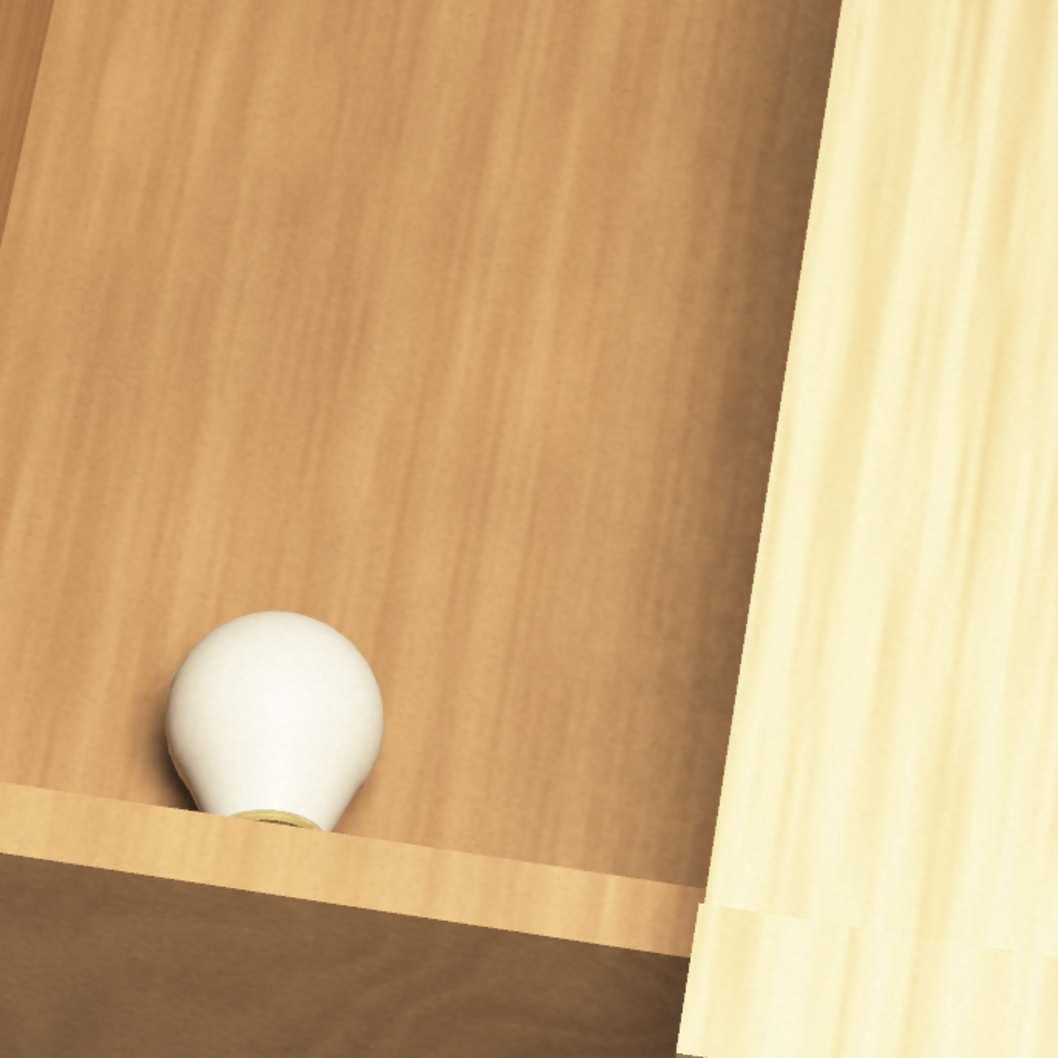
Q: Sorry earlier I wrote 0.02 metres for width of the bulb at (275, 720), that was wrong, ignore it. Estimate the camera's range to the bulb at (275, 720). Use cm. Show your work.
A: True size ~ 2.3 cm
Opposite edges: (168, 700), (382, 733)
Apparent size = sqrt((382 - 168)**2 + (733 - 700)**2) = 217 px
Focal length ~ 7800 px
Distance from the camera = focal length * true size / apparent size = 7800 * 2.3 / 217 = 82.7 cm
